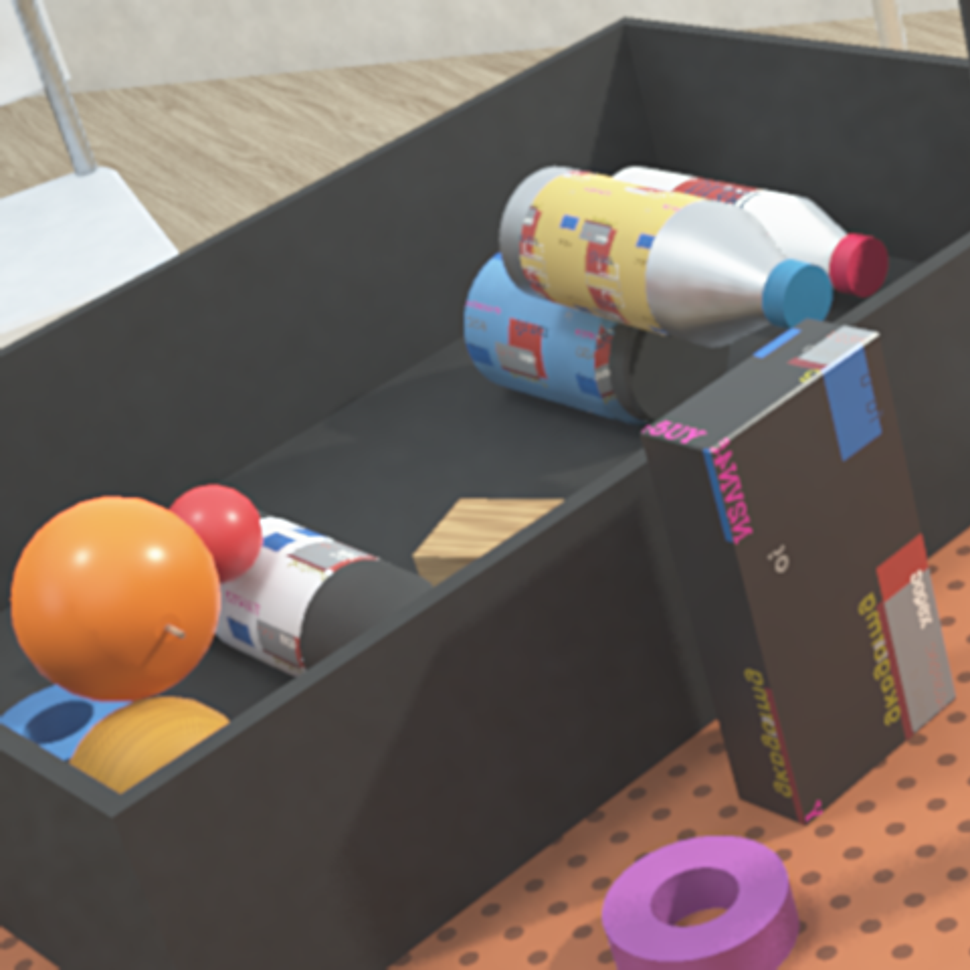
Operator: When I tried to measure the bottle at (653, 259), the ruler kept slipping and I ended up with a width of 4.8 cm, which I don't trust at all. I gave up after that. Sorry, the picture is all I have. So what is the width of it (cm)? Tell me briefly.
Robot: Close to 6.2 cm.
